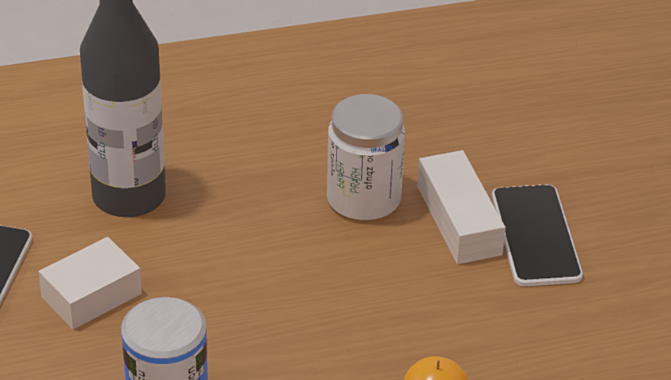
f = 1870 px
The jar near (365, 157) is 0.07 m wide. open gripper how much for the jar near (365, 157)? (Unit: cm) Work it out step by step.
True size ≈ 7.0 cm, as given
There's nothing to calculate: the width is 7.0 cm.
